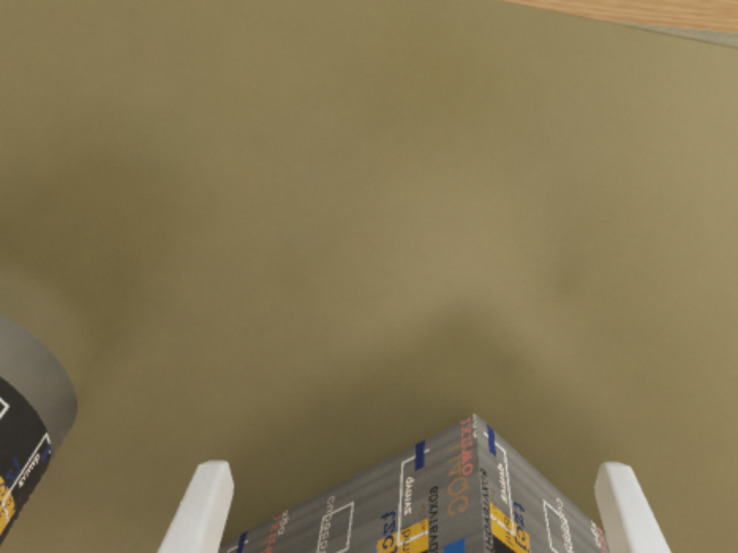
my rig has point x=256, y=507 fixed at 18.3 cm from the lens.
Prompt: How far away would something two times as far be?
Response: 36.6 cm

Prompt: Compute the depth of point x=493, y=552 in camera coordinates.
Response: about 12.6 cm

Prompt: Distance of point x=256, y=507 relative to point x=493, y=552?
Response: about 8.1 cm

